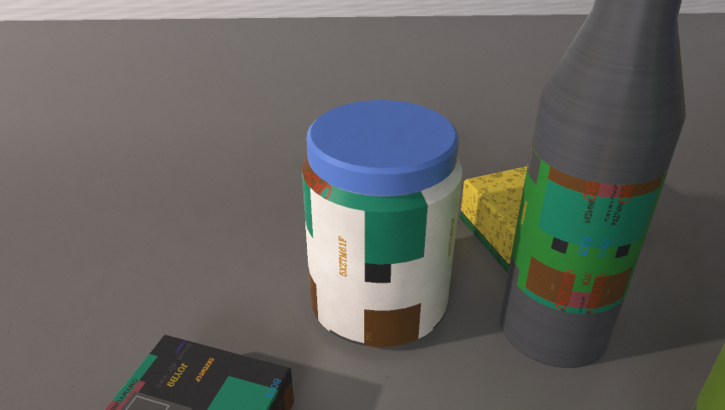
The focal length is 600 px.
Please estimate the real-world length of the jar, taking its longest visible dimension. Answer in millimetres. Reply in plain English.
It's about 130 millimeters long.
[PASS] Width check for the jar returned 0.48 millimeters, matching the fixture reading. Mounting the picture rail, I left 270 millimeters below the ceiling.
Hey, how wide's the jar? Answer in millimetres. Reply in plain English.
About 75 millimeters, going by the photo. Is 0.48 millimeters a typo?
